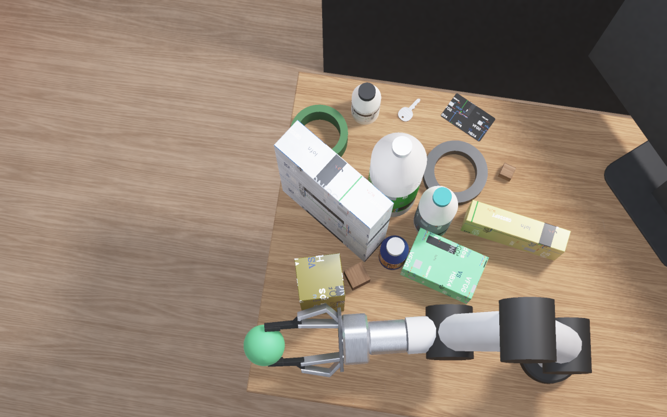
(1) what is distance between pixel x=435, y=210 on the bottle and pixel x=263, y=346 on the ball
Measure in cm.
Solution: My estimate is 35 cm.
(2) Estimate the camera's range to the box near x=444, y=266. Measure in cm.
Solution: 180 cm from the camera.
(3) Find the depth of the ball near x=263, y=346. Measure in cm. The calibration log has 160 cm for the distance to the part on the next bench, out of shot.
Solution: About 168 cm from the camera.
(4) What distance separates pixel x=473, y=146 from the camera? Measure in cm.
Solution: 189 cm or so.
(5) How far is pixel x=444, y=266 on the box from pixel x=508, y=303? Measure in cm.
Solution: Estimated: 36 cm.
